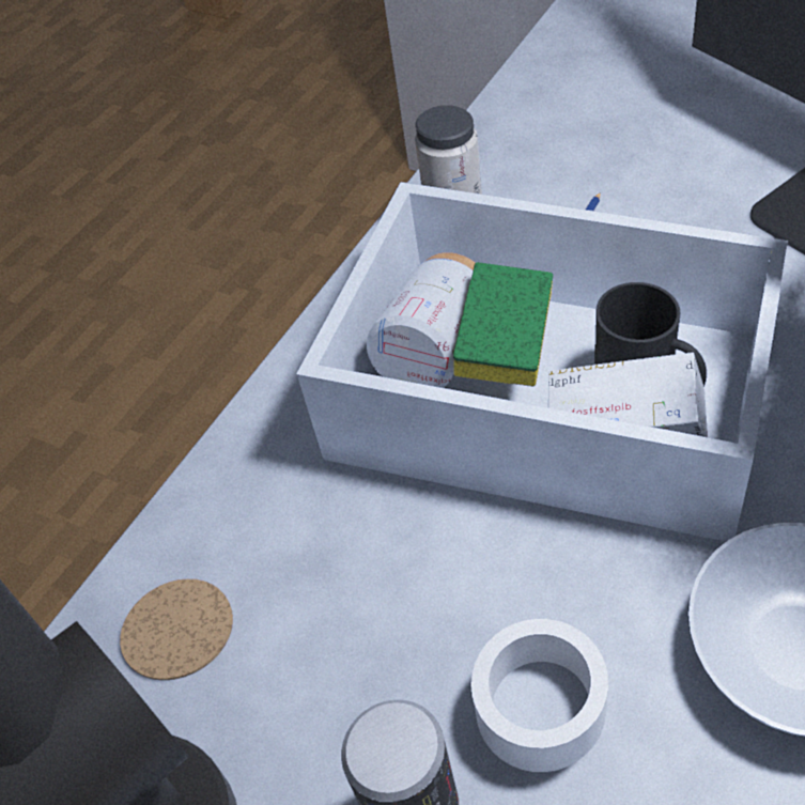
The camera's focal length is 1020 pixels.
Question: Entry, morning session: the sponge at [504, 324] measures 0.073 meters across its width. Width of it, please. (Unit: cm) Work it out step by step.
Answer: Real span ≈ 7.3 cm (as stated)
No estimate is needed, so the answer is 7.3 cm.
